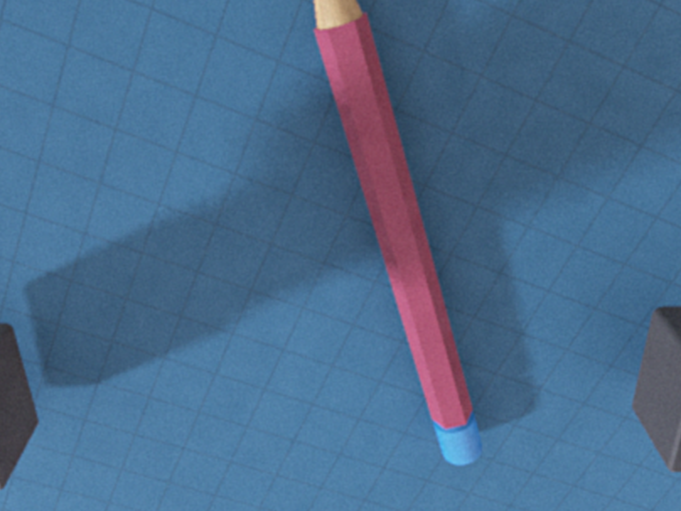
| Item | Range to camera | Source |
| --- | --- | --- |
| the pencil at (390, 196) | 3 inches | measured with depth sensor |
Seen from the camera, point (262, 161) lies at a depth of 3.1 inches.
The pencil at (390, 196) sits 3 inches from the camera.
